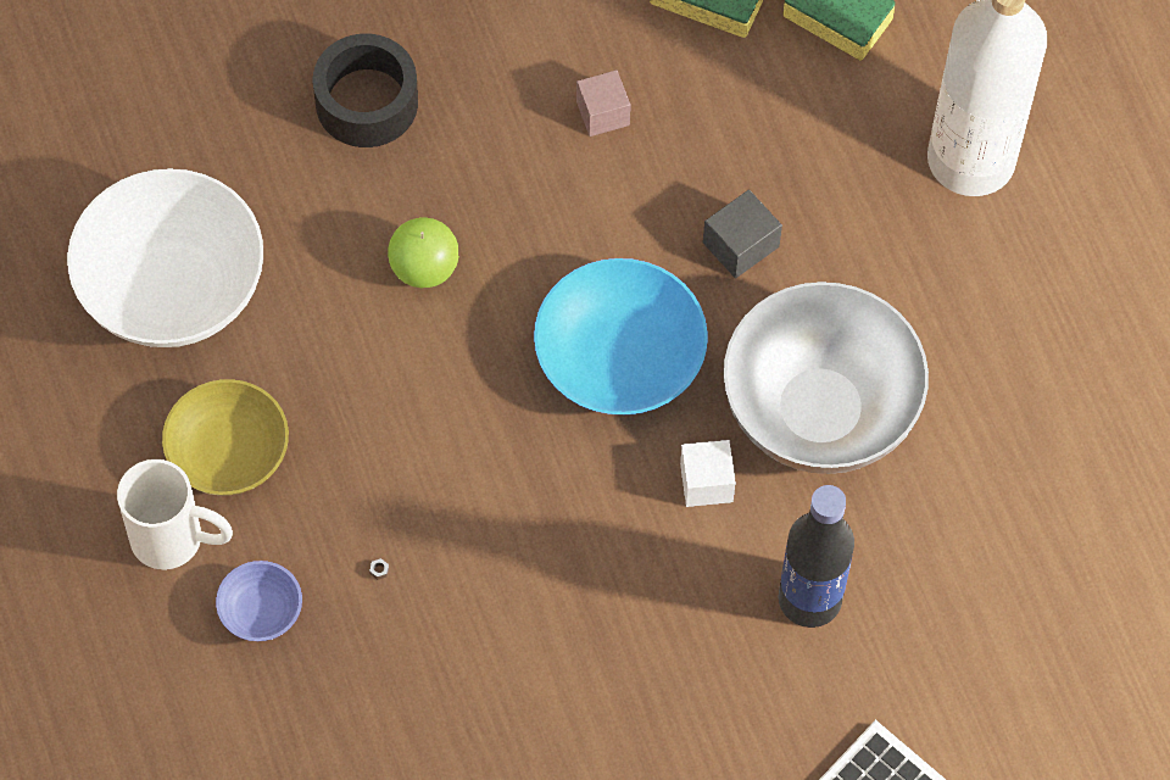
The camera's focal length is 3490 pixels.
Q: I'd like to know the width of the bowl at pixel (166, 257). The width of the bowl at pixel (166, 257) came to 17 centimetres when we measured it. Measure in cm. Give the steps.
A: Actual span: about 17.0 cm, as given
There's nothing to calculate: the width is 17.0 cm.
